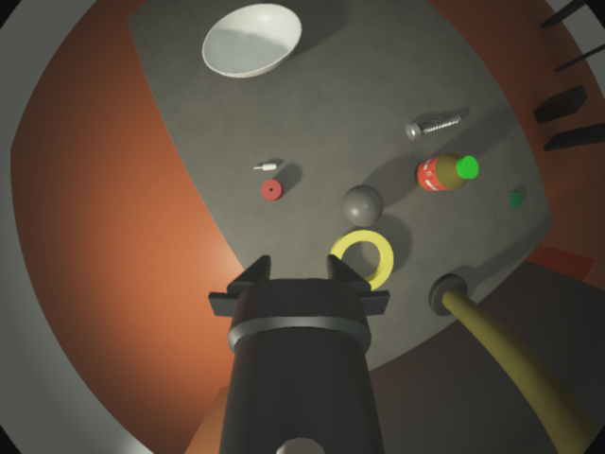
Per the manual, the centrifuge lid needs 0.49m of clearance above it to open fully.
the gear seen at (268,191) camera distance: 0.368m
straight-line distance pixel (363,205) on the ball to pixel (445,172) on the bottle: 0.131m
